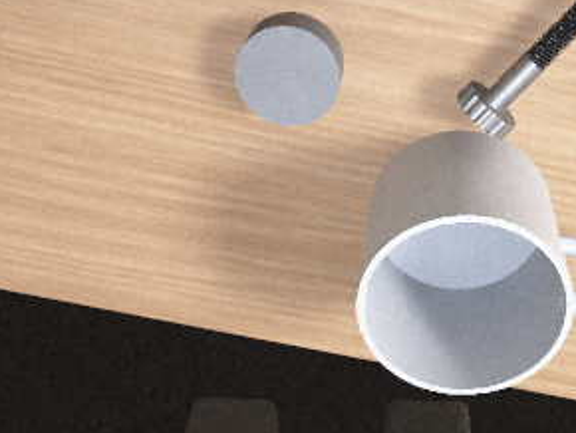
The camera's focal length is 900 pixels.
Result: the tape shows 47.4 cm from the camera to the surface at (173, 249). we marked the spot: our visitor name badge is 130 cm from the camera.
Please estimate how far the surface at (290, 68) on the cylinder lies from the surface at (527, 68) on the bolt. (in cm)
It comes to 10.3 cm.
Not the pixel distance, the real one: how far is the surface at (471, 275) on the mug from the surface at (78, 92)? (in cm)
Straight line: 21.1 cm.
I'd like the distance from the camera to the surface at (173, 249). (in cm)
It's 47.4 cm, as stated.
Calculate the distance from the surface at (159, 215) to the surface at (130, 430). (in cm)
Straight line: 41.3 cm.
